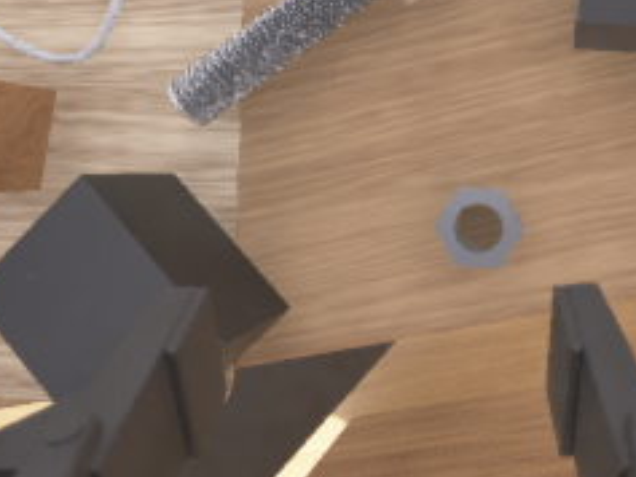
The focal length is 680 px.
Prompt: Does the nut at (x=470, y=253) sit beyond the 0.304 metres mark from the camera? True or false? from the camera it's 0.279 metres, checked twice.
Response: false

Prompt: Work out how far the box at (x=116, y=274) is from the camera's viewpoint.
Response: 0.276 metres

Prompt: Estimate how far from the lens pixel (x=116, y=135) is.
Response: 0.347 metres

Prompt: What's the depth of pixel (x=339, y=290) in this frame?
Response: 0.318 metres

